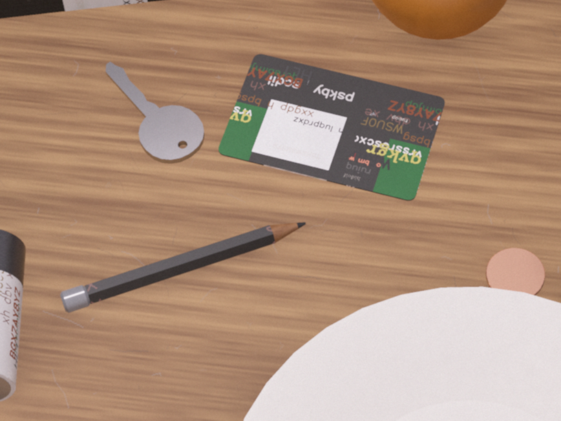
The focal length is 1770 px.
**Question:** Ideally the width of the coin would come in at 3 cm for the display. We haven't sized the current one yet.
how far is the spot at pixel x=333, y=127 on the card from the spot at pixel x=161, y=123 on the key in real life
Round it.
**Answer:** ~7 cm

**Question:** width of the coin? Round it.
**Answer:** 2 cm, roughly.

